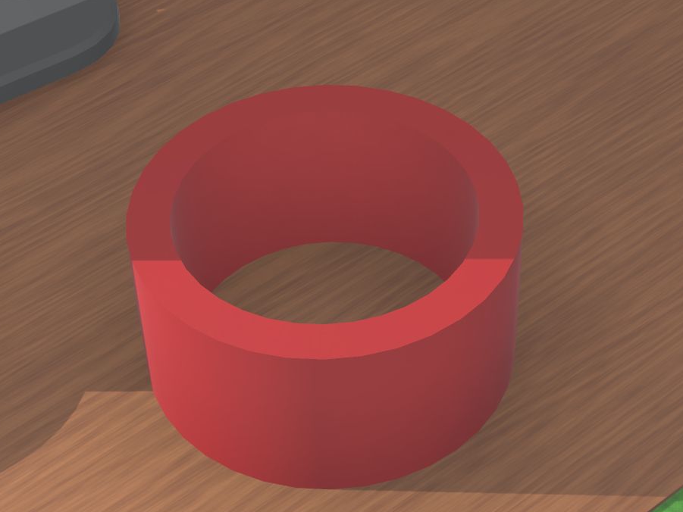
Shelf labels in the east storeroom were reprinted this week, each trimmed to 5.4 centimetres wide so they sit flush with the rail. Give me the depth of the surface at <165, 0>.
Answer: 56.4 centimetres, roughly.
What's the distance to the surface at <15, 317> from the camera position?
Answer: The depth is 46.4 centimetres.
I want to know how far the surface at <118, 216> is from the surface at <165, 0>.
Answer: Roughly 10.4 centimetres in a straight line.
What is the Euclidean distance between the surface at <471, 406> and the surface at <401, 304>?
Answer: About 5.1 centimetres apart.
